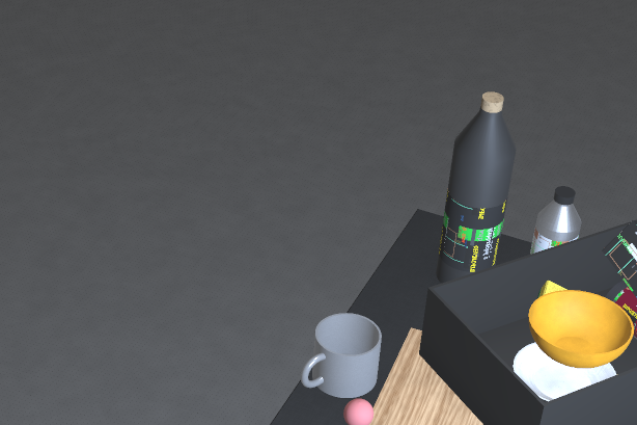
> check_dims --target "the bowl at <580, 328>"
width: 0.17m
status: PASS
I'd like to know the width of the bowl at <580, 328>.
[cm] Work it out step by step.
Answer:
Actual size = 17.0 cm (given)
No estimate is needed, so the answer is 17.0 cm.
